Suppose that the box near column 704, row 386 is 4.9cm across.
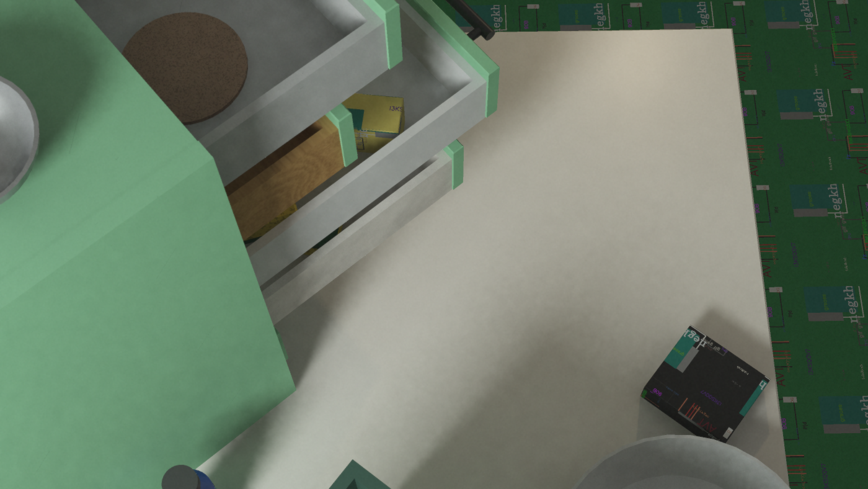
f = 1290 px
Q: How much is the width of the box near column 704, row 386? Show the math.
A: Real span = 4.9 cm (from the question)
So the width is 4.9 cm.
